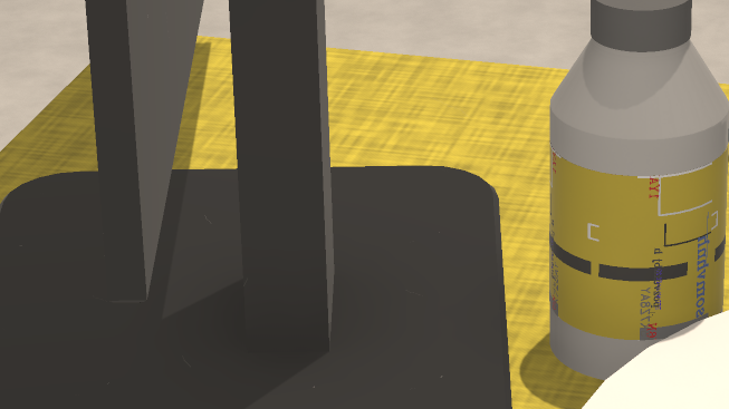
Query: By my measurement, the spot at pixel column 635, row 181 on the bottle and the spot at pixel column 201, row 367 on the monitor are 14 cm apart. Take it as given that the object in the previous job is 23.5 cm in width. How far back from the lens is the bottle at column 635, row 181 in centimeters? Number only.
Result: 79.7
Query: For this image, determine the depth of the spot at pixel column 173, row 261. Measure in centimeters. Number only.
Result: 88.7
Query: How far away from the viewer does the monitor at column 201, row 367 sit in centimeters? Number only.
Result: 82.3
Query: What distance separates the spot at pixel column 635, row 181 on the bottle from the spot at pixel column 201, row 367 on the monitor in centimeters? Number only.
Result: 14
